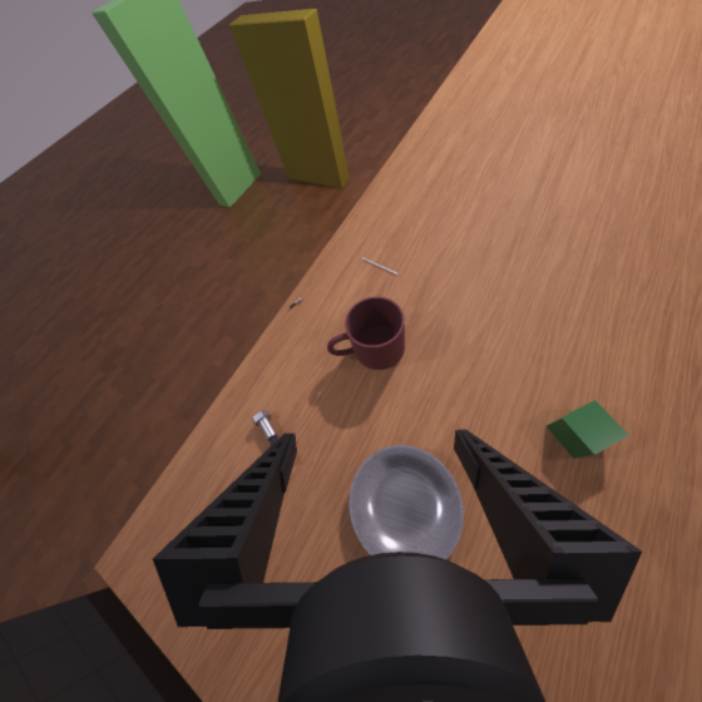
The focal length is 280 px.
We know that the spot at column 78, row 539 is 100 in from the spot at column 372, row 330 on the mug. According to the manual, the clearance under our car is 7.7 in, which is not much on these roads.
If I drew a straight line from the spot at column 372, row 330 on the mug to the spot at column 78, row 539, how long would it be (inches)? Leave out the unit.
100
